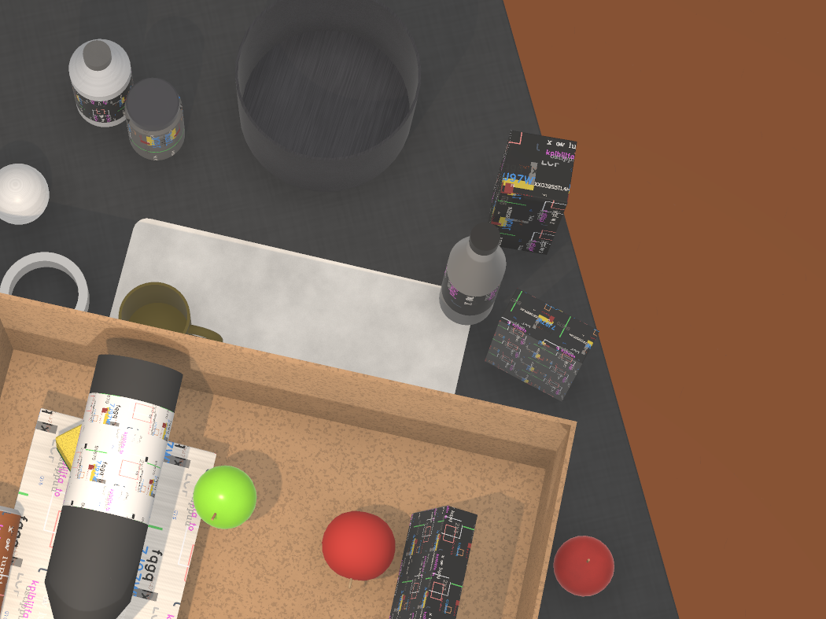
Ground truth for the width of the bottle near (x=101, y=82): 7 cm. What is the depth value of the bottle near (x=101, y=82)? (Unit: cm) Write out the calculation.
Actual span = 7.0 cm, as given
Opposite edges: (72, 88), (132, 78)
Span in pixels = sqrt((132 - 72)^2 + (88 - 78)^2) = 61 px
Focal length ≈ 2310 px
Depth = focal length * actual span / span in pixels = 2310 * 7.0 / 61 = 265.1 cm
